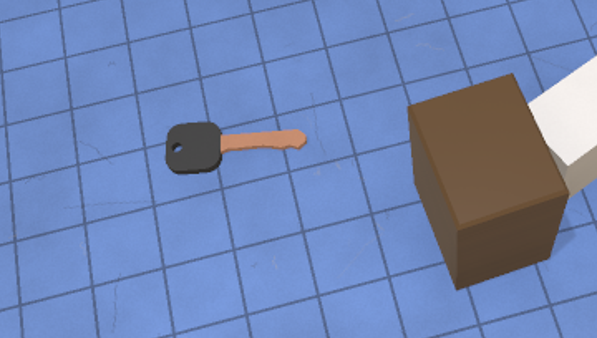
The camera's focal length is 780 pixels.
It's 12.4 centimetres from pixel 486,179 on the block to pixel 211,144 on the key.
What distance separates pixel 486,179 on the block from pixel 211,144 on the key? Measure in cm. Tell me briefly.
From pixel 486,179 on the block to pixel 211,144 on the key it is 12.4 centimetres.
